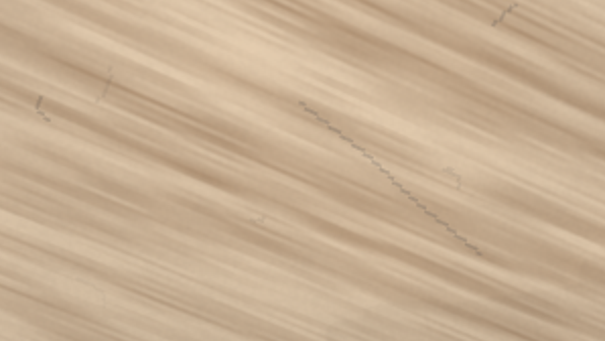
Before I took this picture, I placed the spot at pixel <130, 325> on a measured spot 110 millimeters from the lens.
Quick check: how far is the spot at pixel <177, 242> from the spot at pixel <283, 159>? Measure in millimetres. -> 16 millimeters.
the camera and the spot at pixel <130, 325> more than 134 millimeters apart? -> No.
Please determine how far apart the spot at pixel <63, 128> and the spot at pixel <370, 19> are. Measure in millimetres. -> 36 millimeters.
